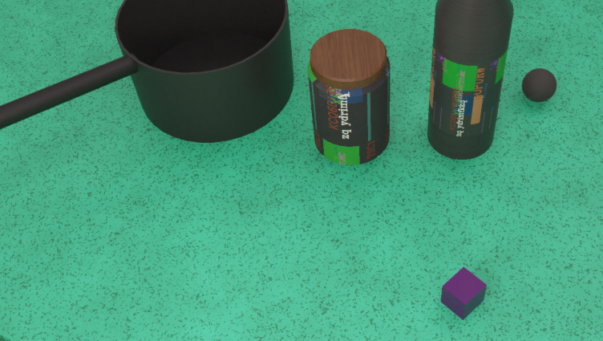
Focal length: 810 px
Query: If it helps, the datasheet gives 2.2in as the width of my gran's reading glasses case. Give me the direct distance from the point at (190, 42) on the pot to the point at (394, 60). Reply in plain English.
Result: Roughly 10.6in.
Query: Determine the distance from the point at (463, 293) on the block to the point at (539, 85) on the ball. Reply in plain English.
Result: I get 11.5in.
